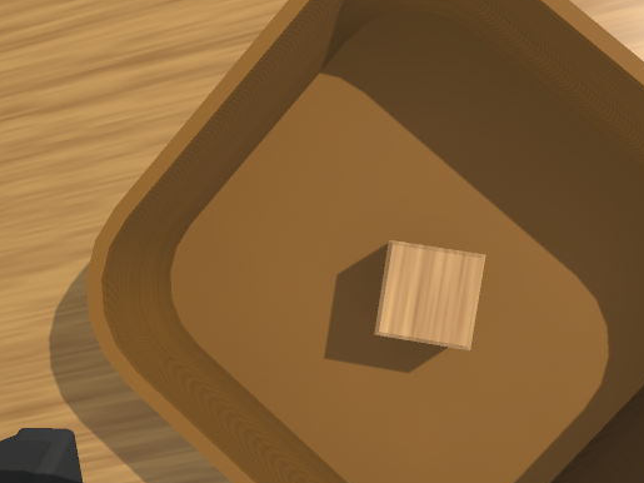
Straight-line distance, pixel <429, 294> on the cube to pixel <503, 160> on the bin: 0.057 meters.
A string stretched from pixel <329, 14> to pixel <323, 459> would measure 0.143 meters.
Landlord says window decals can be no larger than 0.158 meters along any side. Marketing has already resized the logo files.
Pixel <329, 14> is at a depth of 0.194 meters.
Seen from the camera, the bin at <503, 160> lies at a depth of 0.219 meters.
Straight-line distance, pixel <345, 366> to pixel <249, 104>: 0.092 meters.
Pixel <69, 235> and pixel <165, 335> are 0.059 meters apart.
